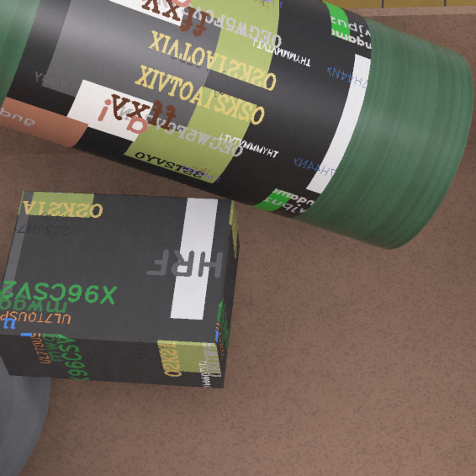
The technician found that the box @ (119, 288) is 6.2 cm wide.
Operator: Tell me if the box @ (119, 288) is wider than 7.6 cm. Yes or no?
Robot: No
